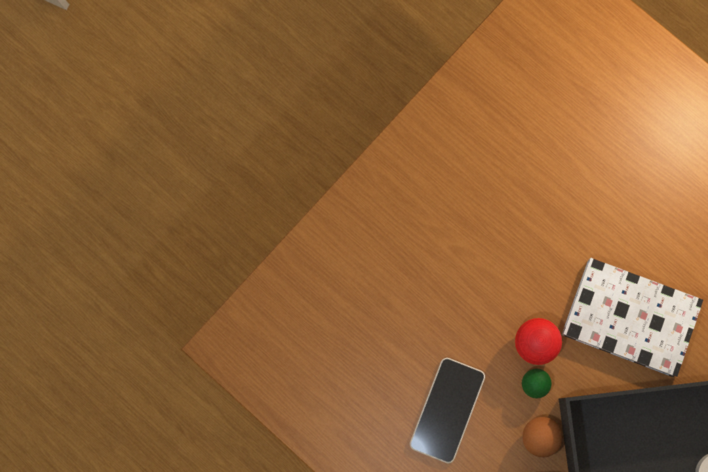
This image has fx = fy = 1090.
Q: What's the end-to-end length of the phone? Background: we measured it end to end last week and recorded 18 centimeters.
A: 18 centimeters.
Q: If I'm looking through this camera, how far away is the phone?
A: About 202 centimeters.
